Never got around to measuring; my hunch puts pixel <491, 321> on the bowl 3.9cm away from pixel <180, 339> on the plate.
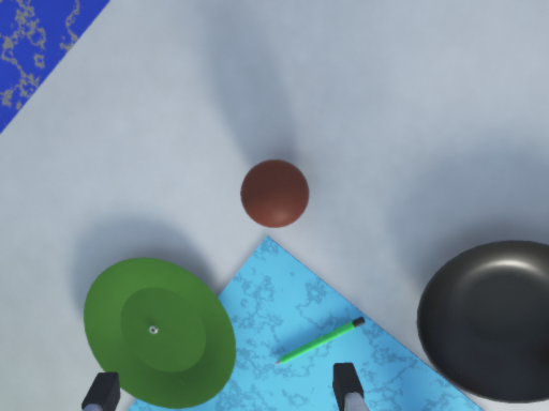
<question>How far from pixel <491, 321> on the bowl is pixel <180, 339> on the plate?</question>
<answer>Somewhere around 38.5cm.</answer>
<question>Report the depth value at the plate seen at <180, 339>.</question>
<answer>Roughly 60.3cm.</answer>
